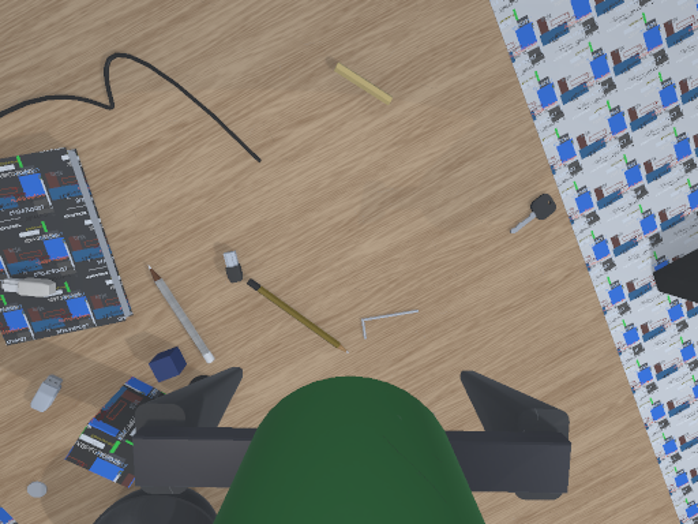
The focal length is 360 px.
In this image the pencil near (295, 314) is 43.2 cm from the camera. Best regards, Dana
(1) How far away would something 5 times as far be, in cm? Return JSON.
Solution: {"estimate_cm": 216}
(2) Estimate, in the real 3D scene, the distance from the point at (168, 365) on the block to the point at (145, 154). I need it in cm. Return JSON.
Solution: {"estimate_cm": 23.3}
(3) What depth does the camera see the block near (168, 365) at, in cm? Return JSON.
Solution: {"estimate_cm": 41.1}
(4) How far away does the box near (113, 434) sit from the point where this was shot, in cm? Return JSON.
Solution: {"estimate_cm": 35.5}
